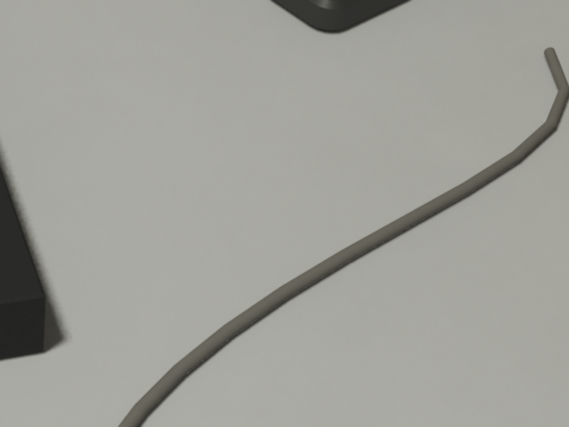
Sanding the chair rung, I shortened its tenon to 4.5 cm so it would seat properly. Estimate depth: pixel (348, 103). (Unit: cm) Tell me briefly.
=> The scene depth at pixel (348, 103) is 46.1cm.
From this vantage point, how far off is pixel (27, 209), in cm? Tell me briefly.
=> The camera is separated from pixel (27, 209) by 40.4cm.
